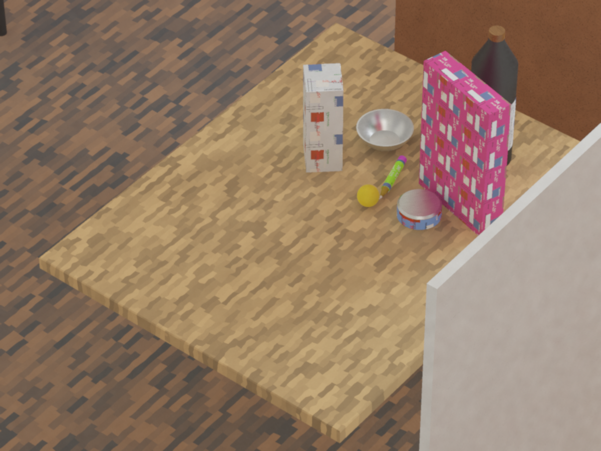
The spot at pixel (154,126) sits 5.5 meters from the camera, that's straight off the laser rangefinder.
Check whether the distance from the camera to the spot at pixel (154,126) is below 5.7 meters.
Yes
